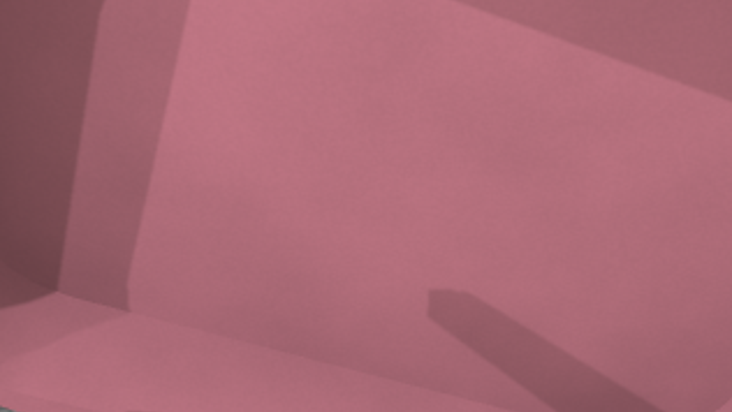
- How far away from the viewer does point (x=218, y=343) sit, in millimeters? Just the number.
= 181
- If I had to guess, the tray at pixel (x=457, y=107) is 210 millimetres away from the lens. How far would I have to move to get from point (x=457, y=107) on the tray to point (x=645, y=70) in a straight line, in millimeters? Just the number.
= 30
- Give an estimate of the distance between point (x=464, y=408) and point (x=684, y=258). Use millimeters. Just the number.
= 59
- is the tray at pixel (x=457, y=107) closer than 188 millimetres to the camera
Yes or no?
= yes
